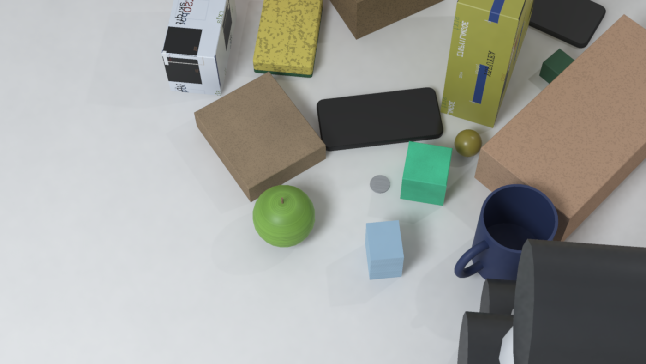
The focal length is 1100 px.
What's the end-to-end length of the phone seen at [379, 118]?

about 14.2 centimetres

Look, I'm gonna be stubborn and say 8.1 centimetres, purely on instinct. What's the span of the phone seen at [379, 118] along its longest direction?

about 14.2 centimetres

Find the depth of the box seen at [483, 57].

about 117.5 centimetres

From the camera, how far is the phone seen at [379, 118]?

about 128.5 centimetres

